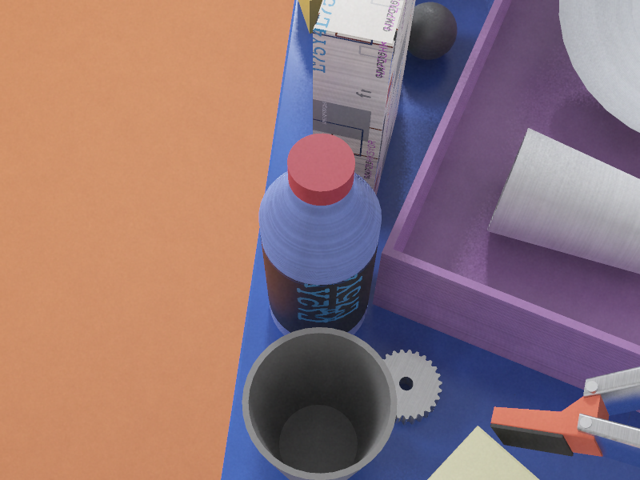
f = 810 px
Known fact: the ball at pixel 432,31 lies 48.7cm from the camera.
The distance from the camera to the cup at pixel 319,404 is 41.3cm.
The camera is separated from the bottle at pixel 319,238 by 33cm.
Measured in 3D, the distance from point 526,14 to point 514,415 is 32.7cm.
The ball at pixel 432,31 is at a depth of 48.7cm.
